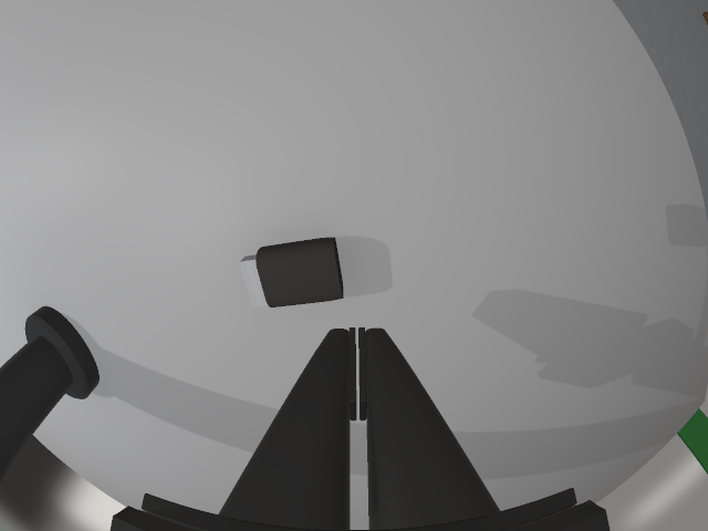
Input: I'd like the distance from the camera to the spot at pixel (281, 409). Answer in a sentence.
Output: I'd say 7.4 centimeters.
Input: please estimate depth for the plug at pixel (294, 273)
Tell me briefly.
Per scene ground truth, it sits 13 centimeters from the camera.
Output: Depth: 13 centimeters.
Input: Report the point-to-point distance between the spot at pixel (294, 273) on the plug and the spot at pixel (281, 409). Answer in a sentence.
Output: I get 6.7 centimeters.
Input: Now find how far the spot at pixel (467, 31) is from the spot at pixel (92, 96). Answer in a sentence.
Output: It comes to 20.6 centimeters.
